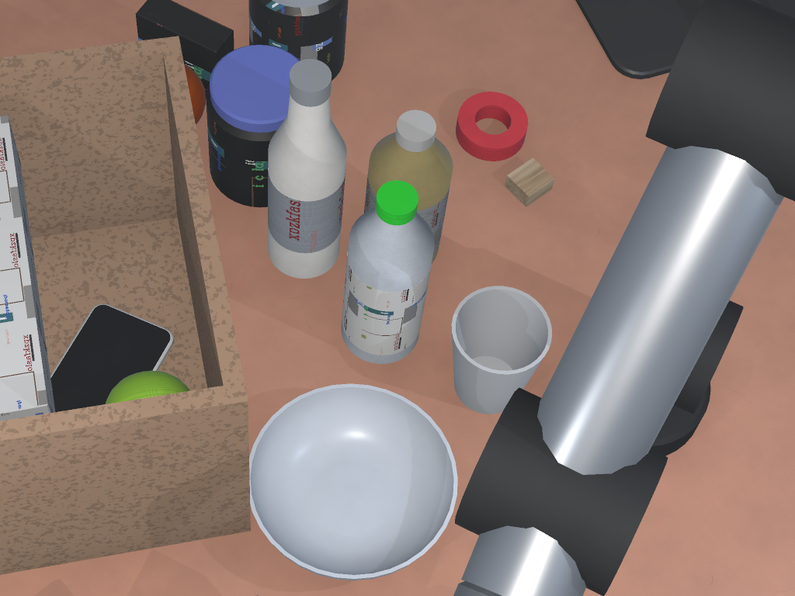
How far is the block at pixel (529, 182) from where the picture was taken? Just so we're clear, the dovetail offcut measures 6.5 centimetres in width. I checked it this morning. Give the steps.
Physical size: about 3.4 cm
Edges: (515, 196), (542, 168)
Size in the image = sqrt((542 - 515)^2 + (196 - 168)^2) = 39 px
Focal length: about 1550 px
Depth = focal length * physical size / size in the image = 1550 * 3.4 / 39 = 135.1 cm
